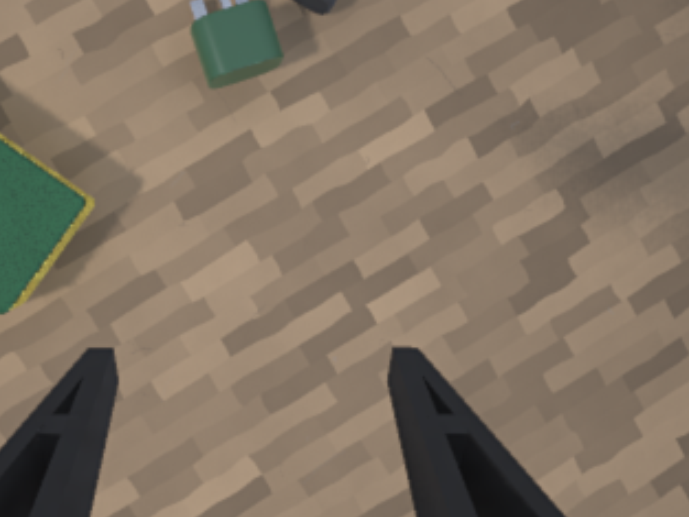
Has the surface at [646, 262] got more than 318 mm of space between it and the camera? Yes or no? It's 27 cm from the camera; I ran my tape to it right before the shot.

no

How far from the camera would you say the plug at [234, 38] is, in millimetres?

Along the camera's viewing axis, the plug at [234, 38] is 198 mm out.

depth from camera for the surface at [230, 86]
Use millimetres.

Relative to the camera, the surface at [230, 86] sits at a depth of 222 mm.

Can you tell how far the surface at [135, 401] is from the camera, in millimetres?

The surface at [135, 401] has a depth from the camera of 223 mm.

